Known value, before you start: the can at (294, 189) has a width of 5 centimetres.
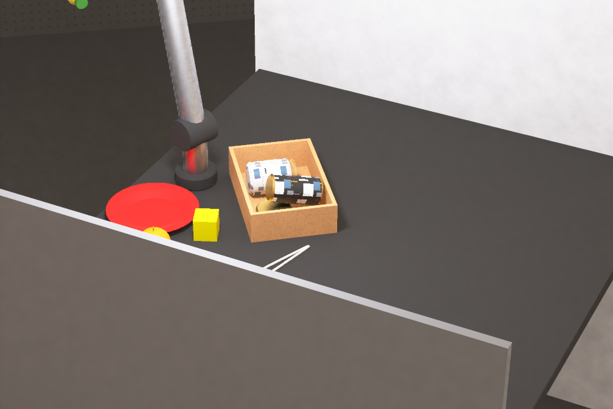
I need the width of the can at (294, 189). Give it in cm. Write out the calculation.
Physical span = 5.0 cm (as stated)
So the width is 5.0 cm.
